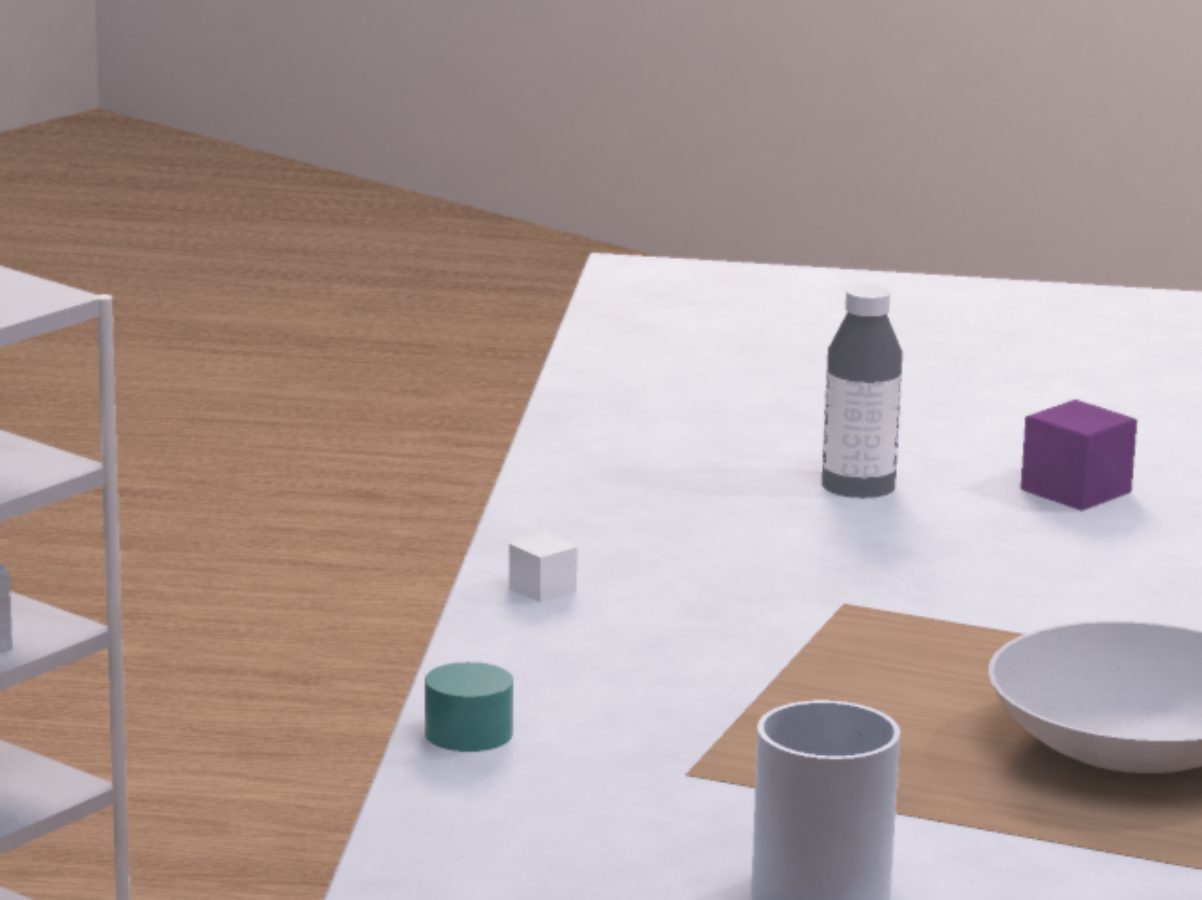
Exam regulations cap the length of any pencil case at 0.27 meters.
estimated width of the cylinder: 0.05 meters.
